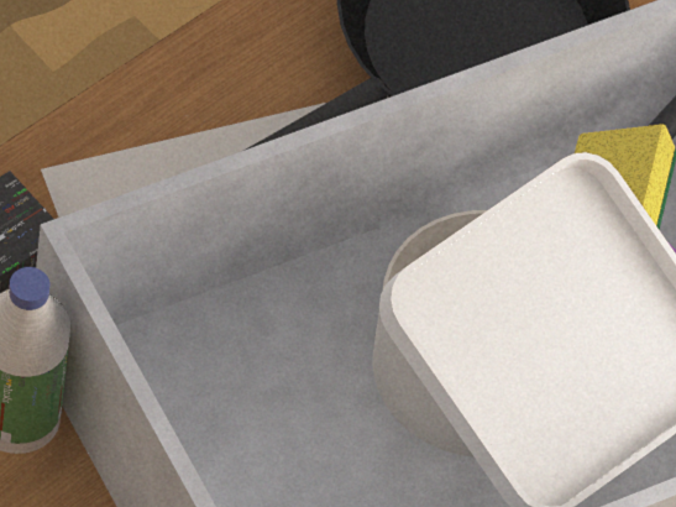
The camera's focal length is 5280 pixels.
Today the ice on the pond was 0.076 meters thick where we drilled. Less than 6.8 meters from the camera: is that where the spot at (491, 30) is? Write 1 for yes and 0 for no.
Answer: 1
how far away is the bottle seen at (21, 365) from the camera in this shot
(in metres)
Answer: 3.96 meters
